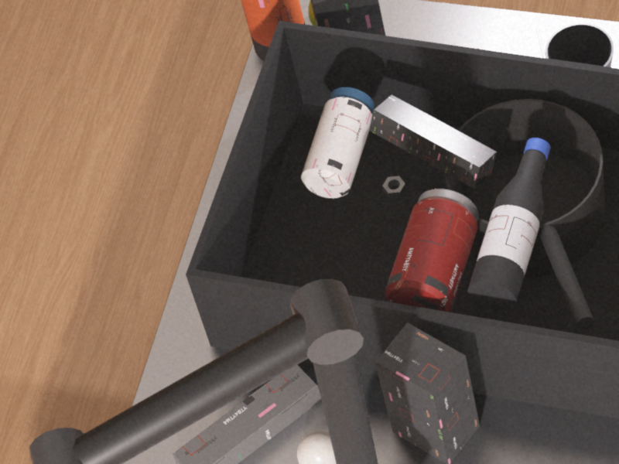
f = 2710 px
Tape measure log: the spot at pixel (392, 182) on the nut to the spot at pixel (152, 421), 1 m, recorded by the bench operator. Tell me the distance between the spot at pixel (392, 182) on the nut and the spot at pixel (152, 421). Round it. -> 1 m
